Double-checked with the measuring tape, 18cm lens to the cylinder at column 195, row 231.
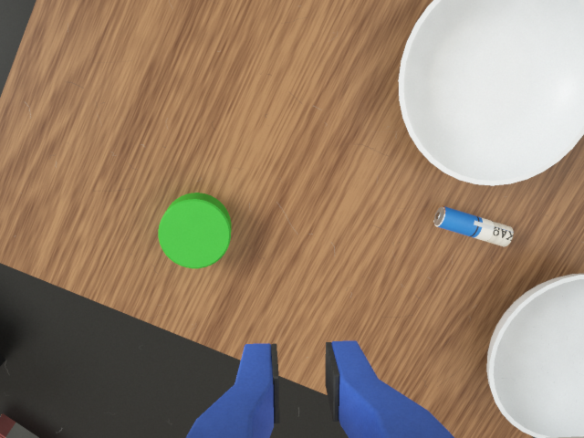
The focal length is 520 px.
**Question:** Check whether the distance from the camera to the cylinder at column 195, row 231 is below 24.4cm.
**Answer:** Yes.

